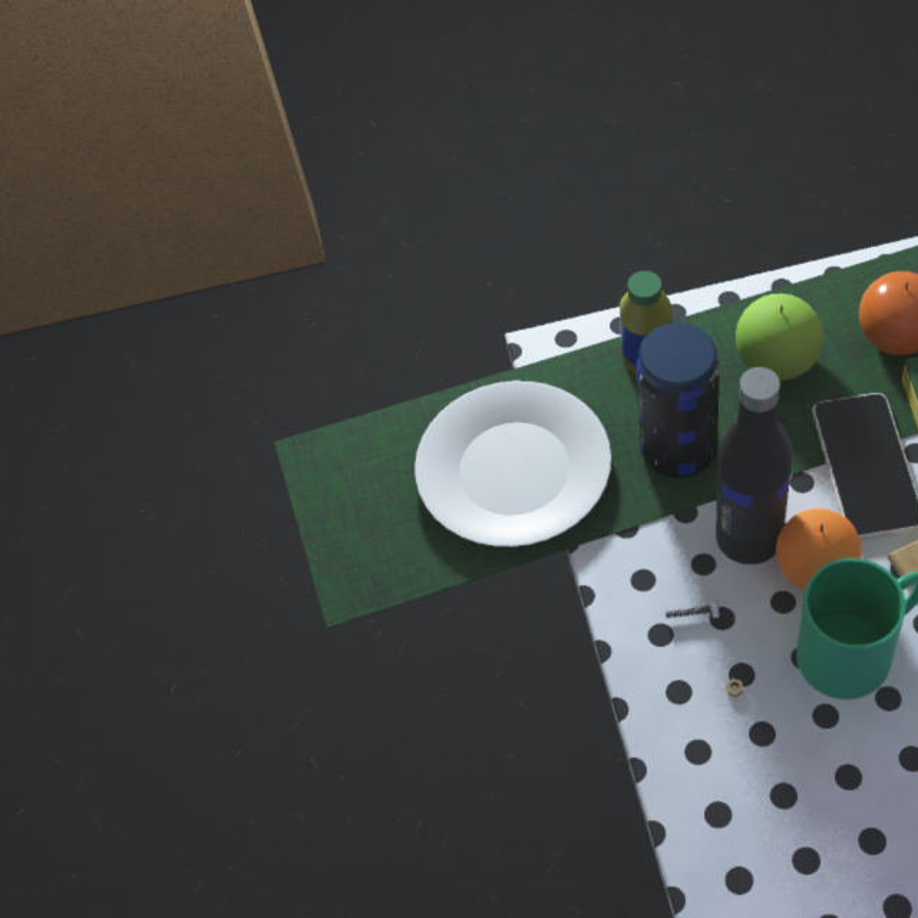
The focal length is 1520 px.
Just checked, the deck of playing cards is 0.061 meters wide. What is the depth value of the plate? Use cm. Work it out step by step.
Real size ≈ 17.6 cm
Edges: (415, 464), (610, 464)
Apparent size = 610 − 415 = 195 px
Distance from the camera = focal length × real size / apparent size = 1520 × 17.6 / 195 = 137.2 cm
